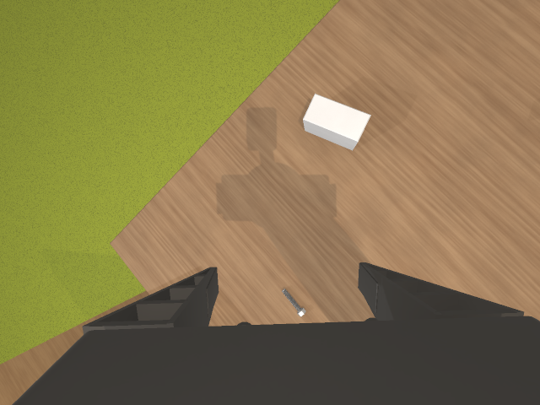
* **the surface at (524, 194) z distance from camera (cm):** 25.9
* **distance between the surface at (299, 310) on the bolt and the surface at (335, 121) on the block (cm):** 22.3
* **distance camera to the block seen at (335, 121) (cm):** 25.4
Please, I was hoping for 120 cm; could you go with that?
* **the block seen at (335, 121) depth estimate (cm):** 25.4
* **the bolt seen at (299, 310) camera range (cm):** 29.8
